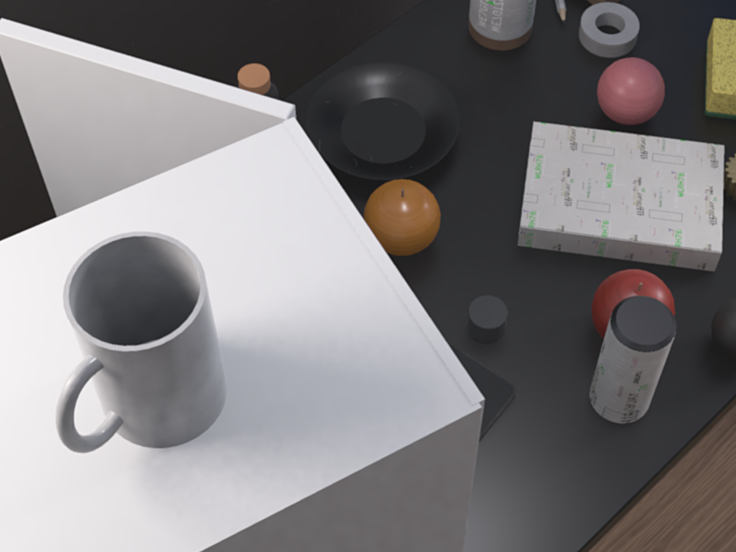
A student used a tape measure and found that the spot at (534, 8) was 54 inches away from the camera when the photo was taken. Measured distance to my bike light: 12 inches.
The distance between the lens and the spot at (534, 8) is 54 inches.
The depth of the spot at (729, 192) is 50.4 inches.
